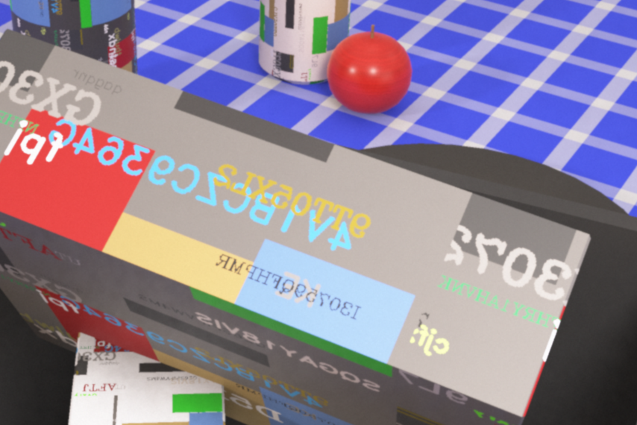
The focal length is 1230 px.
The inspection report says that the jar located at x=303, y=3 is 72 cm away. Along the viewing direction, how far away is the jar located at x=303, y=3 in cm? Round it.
72

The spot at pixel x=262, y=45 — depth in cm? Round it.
75

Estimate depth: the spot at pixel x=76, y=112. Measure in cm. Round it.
30

